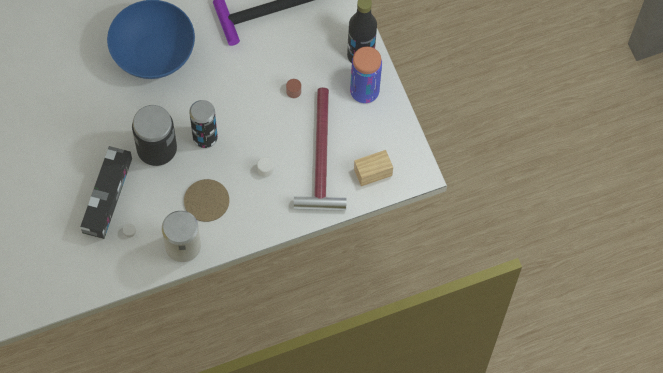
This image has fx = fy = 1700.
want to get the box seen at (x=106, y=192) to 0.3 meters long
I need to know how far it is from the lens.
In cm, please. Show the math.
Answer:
Physical span ≈ 19.6 cm
Edges: (91, 235), (121, 149)
Apparent span = √((121 - 91)² + (235 - 149)²) = 91 px
Distance from the camera = focal length × physical span / apparent span = 1700 × 19.6 / 91 = 366.2 cm
